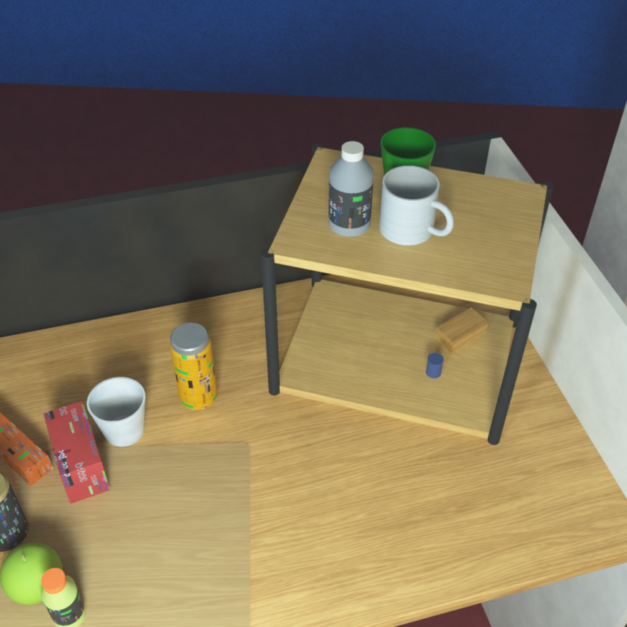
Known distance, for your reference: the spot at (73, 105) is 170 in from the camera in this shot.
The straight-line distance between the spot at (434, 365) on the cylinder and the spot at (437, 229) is 14 in.
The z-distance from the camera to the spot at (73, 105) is 170 in.
